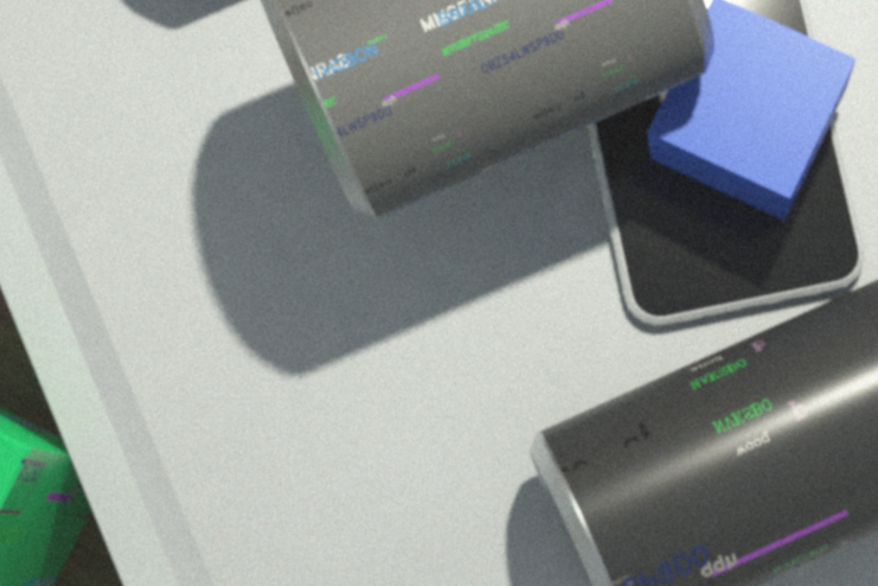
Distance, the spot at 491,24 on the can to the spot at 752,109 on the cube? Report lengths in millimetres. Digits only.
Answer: 94
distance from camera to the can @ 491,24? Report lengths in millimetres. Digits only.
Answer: 581
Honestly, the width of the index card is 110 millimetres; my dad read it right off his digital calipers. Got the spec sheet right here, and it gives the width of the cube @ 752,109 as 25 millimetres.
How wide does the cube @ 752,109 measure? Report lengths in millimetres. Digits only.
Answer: 25
